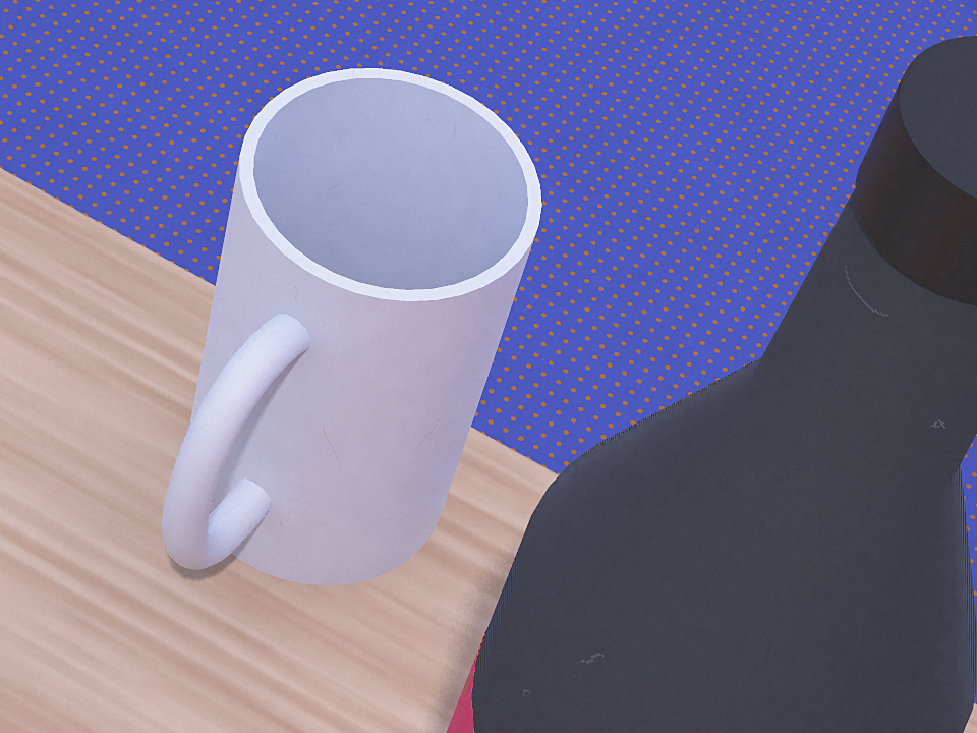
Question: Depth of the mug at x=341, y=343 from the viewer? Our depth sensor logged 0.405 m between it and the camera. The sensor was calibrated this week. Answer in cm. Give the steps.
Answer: Distance from the camera = 40.5 cm, as given
So the depth is 40.5 cm.
